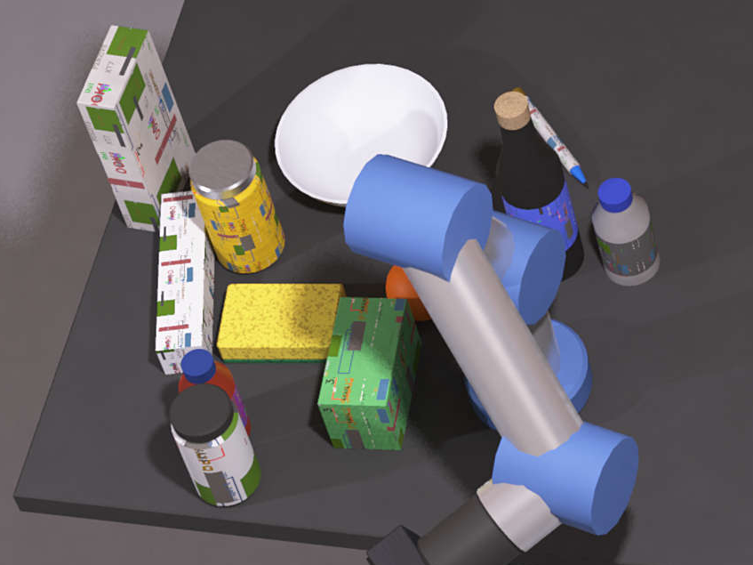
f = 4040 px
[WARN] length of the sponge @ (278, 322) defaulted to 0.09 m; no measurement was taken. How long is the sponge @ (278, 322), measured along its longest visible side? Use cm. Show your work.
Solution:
Depth ≈ 376.2 cm
Opposite edges: (220, 323), (334, 323)
Size in the image = 334 - 220 = 114 px
Real size = depth * size in the image / focal length = 376.2 * 114 / 4040 = 10.6 cm
